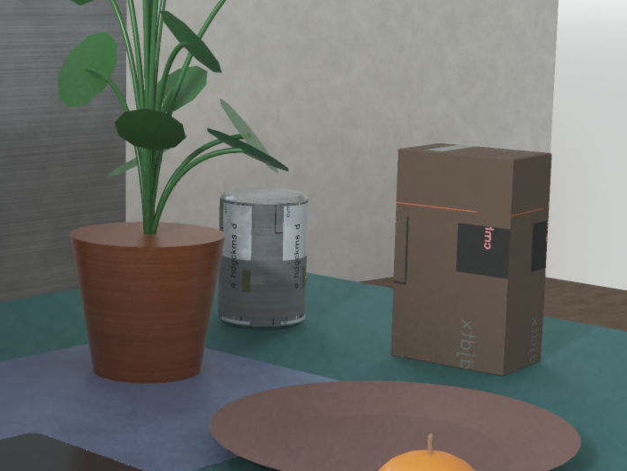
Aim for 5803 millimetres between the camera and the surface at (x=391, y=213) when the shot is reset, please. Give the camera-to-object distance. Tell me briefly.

About 5856 millimetres.

